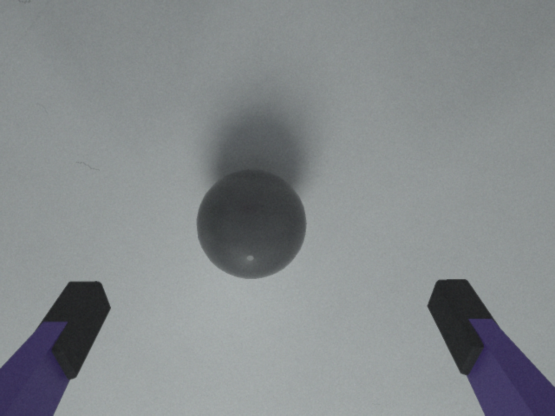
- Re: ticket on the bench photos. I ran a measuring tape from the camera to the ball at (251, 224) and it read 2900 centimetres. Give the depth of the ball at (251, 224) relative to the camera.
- I think there's been a mix-up: it looks like 11.1 centimetres, not 2900 centimetres.
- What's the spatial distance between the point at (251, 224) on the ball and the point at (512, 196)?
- 12.6 centimetres
